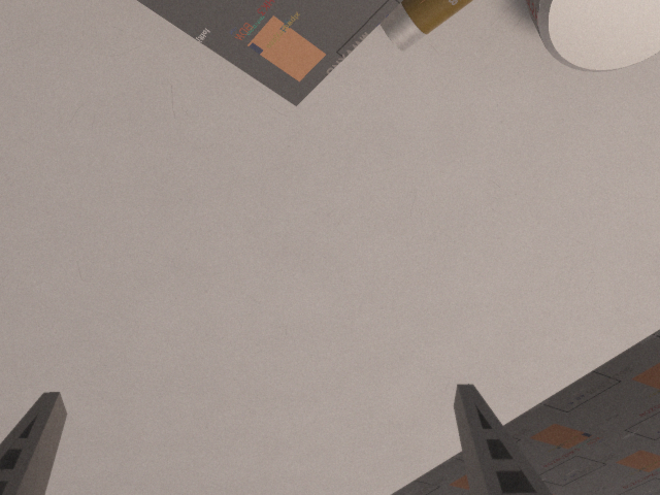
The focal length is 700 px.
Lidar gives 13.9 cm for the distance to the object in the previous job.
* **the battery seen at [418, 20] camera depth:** 36.3 cm.
